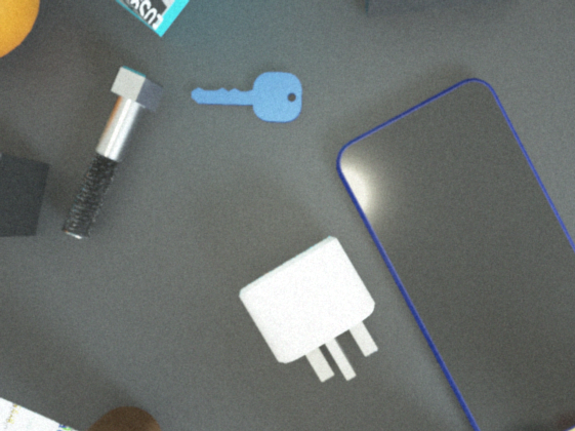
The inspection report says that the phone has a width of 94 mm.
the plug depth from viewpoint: 256 mm
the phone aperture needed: 94 mm
